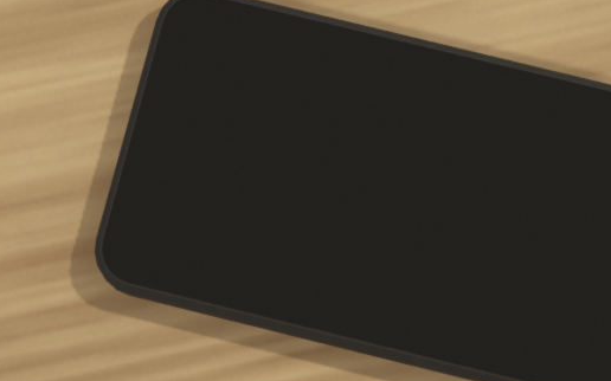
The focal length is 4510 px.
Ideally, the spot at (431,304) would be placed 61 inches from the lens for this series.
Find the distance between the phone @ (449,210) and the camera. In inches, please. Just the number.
41.7
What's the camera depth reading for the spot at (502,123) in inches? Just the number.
41.8
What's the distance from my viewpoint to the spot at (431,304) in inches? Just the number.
41.6
